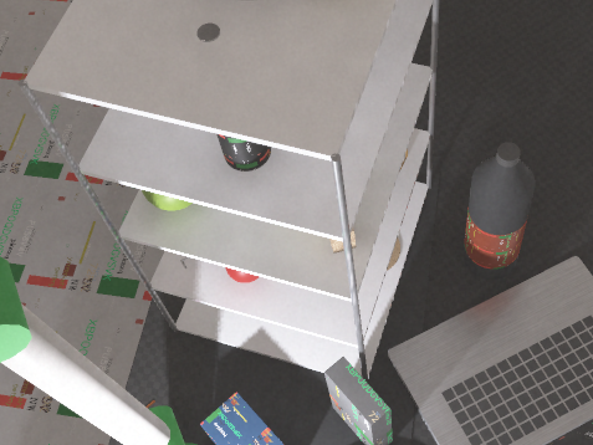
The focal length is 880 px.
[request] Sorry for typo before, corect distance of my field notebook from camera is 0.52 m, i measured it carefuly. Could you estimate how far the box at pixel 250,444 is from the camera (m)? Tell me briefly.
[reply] Maybe 1.244 m.
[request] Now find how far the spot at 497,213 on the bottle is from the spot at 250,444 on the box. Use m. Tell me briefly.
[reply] Roughly 0.471 m.
